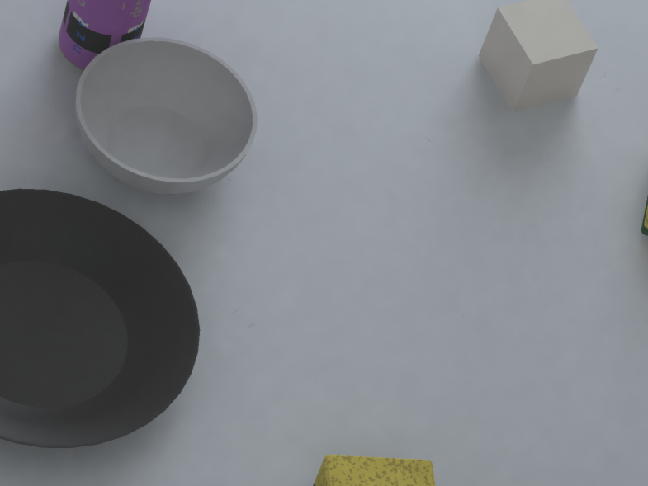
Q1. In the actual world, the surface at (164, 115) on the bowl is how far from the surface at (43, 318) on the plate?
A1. A string stretched from the surface at (164, 115) on the bowl to the surface at (43, 318) on the plate would measure 19 centimeters.

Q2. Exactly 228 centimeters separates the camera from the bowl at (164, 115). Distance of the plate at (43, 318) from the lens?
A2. The distance from the camera to the plate at (43, 318) is 216 centimeters.

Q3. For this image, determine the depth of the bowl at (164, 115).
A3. The depth at the bowl at (164, 115) is 228 centimeters.

